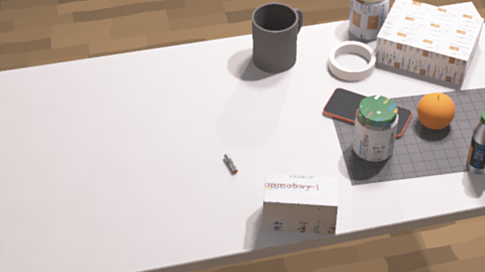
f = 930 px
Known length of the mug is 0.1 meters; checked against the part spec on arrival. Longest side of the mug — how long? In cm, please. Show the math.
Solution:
True size ≈ 10.0 cm, as given
There's nothing to calculate: the length is 10.0 cm.
